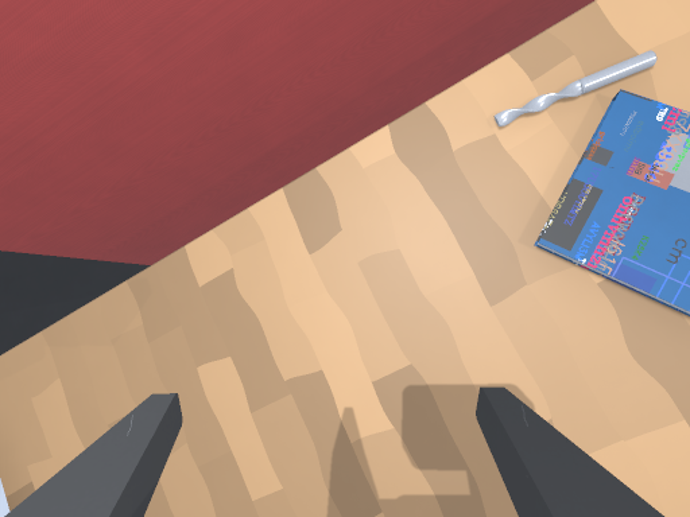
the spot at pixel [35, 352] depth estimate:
46 cm.
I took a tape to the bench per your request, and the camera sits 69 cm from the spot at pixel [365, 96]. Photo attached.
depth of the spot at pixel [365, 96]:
69 cm.
